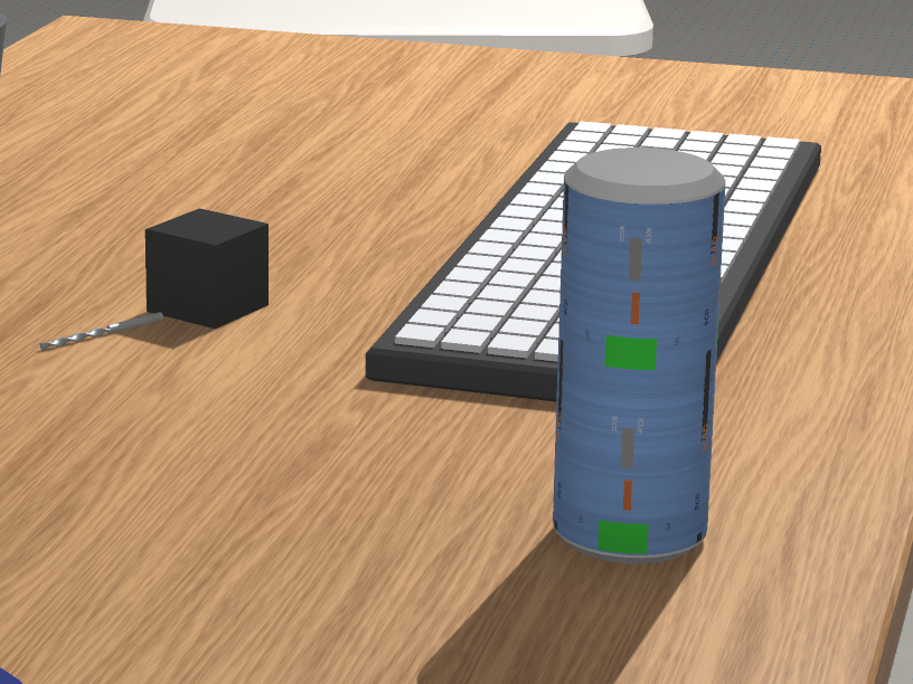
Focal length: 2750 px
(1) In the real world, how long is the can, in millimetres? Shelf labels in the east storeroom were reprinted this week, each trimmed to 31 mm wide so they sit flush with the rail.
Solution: 140
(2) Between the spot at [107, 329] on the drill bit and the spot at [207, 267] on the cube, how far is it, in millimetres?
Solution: 49
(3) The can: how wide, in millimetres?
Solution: 52
